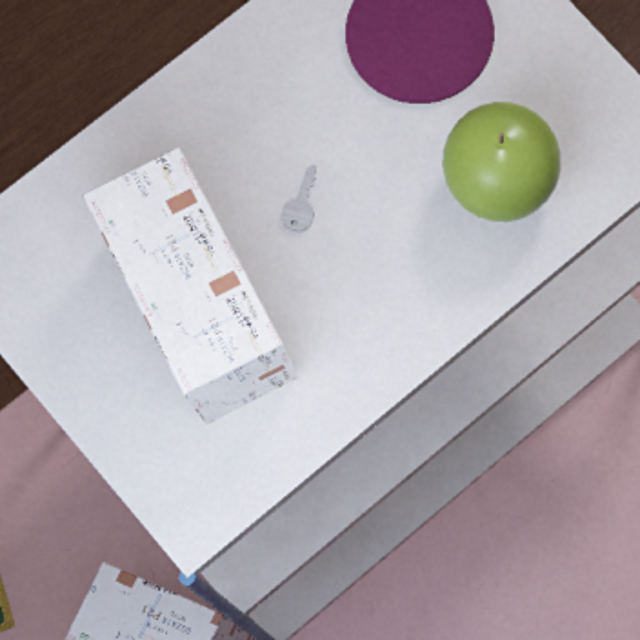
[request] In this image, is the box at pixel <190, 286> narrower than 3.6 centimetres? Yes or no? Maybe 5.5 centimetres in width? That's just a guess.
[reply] No
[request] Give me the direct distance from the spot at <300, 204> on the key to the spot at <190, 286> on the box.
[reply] 11.1 centimetres
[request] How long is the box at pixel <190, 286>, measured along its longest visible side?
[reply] 14.1 centimetres
